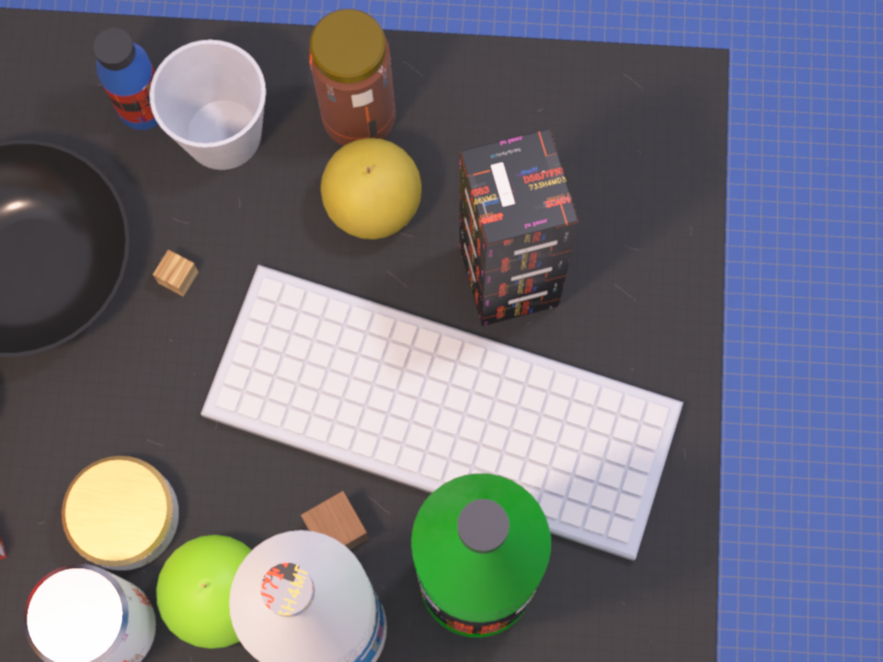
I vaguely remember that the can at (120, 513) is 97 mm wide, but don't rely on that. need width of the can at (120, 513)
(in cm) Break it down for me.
Distance ≈ 118.7 cm
Opposite edges: (79, 473), (160, 554)
Size in pixels = sqrt((160 - 79)^2 + (554 - 473)^2) = 115 px
Focal length ≈ 1550 px
Physical size = distance * size in pixels / focal length = 118.7 * 115 / 1550 = 8.8 cm
